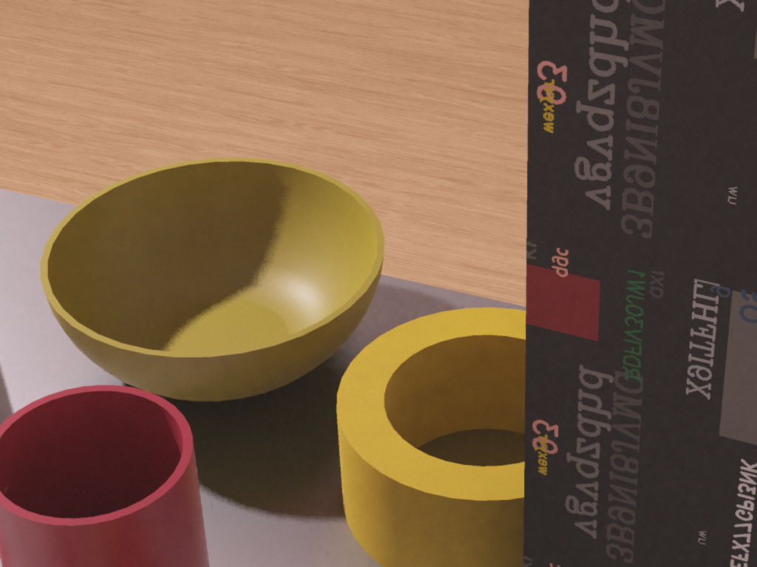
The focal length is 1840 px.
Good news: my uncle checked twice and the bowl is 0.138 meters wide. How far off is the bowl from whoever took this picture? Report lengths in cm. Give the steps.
Actual size = 13.8 cm (your figure)
Opposite edges: (41, 279), (379, 279)
Size in the image = 379 - 41 = 338 px
Depth = focal length * actual size / size in the image = 1840 * 13.8 / 338 = 75.1 cm
